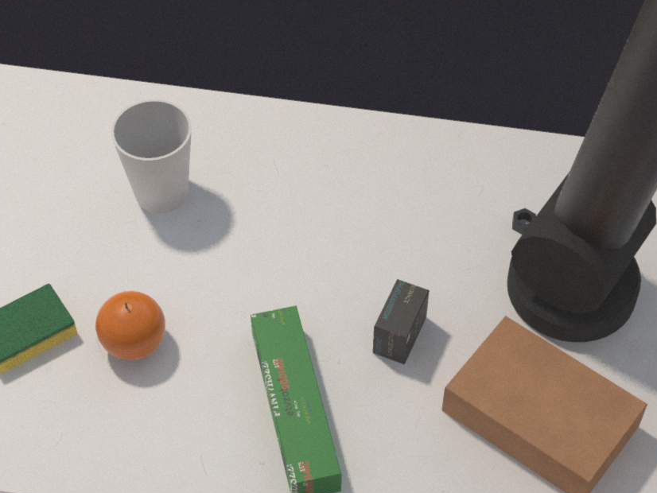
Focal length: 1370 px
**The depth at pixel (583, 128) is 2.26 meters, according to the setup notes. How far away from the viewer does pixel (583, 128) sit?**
2.26 meters

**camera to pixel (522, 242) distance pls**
about 1.61 meters

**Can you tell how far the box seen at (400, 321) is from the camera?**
about 1.64 meters

